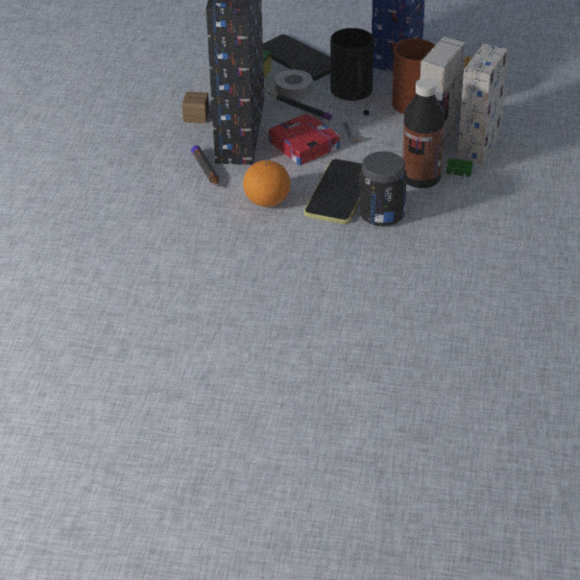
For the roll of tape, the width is 0.06 m.
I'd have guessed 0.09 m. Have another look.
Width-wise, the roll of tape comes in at 0.06 m.
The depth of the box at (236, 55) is 2.02 m.
